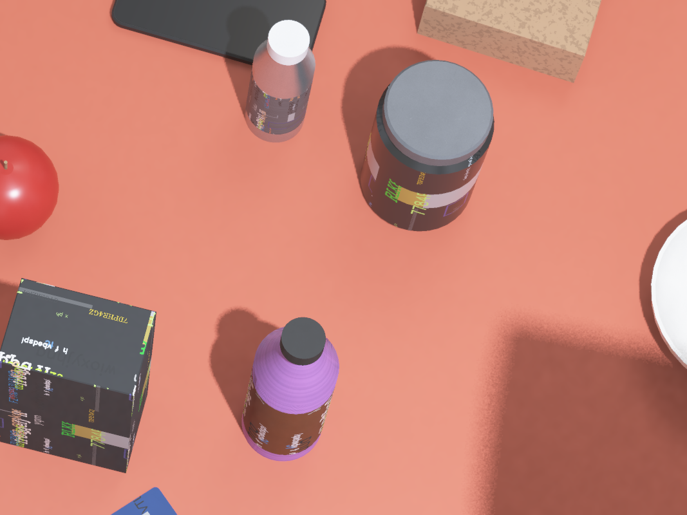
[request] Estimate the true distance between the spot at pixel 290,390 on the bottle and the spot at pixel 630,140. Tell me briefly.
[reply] About 1.3 feet.
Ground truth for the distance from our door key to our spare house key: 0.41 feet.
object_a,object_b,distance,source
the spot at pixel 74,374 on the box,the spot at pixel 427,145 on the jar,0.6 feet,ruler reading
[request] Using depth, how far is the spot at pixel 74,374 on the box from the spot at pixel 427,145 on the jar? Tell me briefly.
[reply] Straight line: 0.6 feet.
